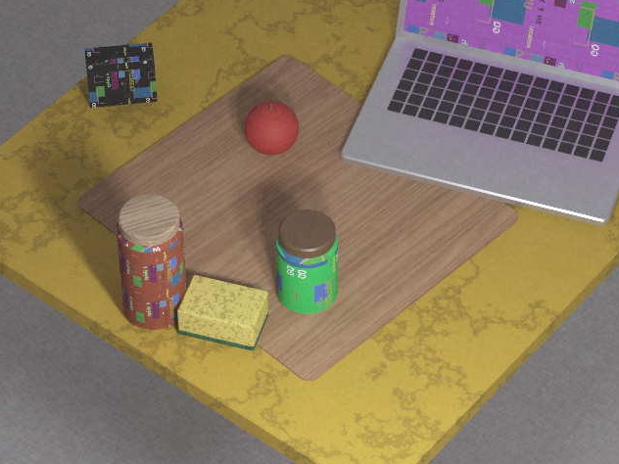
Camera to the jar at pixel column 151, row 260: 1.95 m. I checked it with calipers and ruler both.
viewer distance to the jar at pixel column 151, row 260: 1.95 m
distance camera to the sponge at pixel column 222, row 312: 1.99 m
